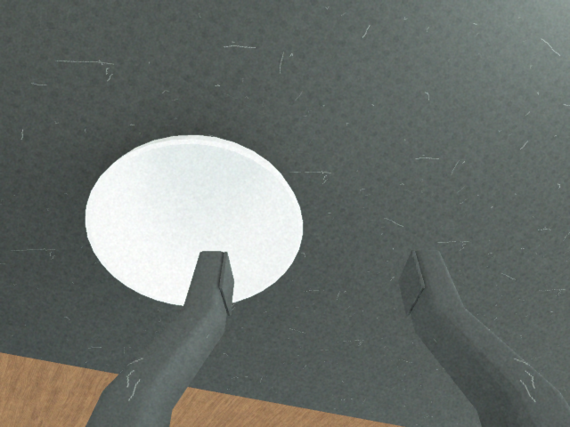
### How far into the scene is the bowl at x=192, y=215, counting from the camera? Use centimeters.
About 30.9 cm

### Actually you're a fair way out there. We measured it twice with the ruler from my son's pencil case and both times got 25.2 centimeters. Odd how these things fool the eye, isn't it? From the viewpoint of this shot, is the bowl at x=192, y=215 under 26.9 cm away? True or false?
True

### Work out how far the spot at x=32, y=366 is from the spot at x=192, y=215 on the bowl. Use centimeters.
About 143.3 cm

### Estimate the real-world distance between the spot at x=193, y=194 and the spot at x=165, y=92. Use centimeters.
About 6.8 cm

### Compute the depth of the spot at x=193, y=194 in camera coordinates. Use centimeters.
About 24.2 cm

